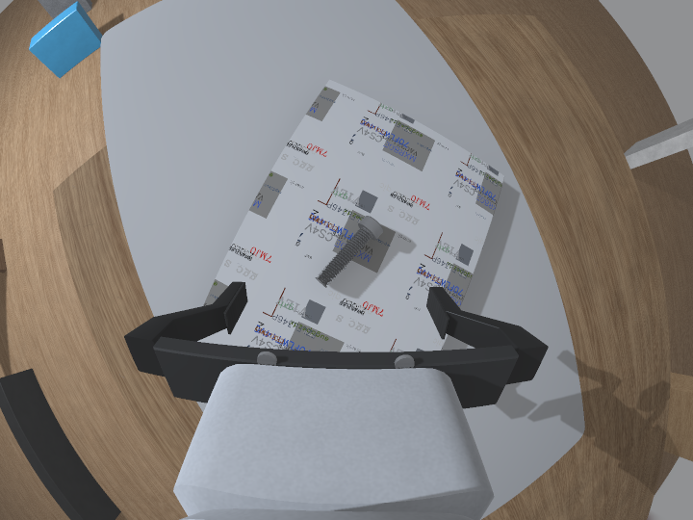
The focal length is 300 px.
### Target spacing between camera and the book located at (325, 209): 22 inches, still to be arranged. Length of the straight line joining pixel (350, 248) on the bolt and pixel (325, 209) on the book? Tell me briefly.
Roughly 1.3 inches.

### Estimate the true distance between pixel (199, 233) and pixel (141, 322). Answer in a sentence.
It comes to 3.3 inches.

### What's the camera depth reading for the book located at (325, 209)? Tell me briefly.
Somewhere near 7.6 inches.

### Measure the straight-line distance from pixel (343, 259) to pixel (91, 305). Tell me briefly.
Estimated: 8.3 inches.

